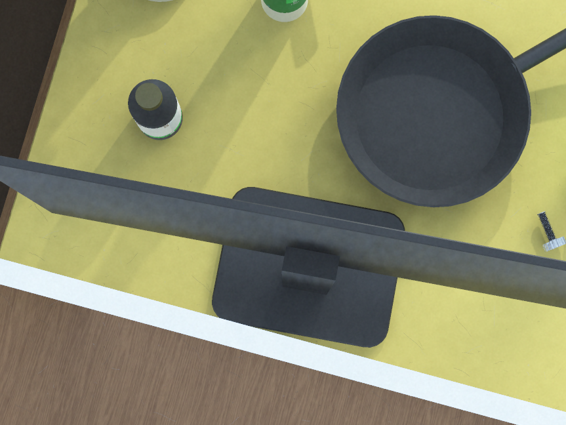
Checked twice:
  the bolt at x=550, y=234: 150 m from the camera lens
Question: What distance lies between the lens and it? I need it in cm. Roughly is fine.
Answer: 150 m can't be right. It looks like about 146 centimetres.

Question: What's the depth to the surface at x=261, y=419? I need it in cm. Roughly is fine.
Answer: ~220 centimetres.

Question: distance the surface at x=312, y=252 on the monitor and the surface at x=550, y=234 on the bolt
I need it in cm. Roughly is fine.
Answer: ~40 centimetres.

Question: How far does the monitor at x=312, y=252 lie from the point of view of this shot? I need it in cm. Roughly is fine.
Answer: ~119 centimetres.

